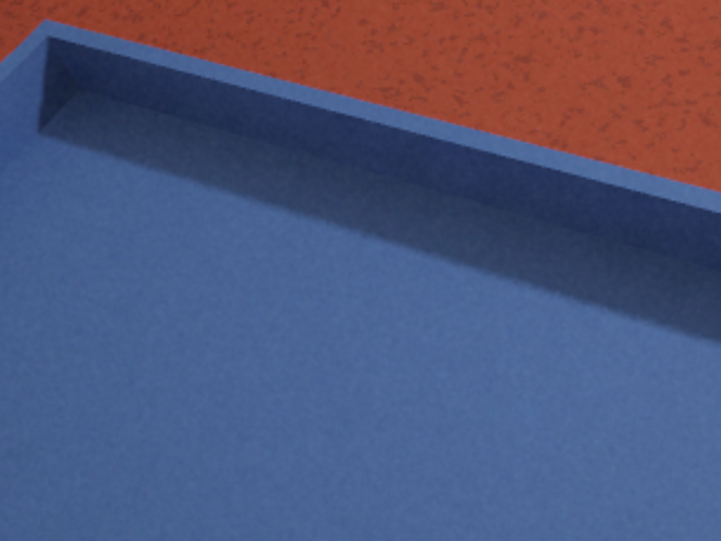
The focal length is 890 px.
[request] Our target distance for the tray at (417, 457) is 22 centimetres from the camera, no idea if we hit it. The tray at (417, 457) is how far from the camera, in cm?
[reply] Roughly 17.1 centimetres.
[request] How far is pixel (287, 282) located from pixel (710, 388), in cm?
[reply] ~9.4 centimetres
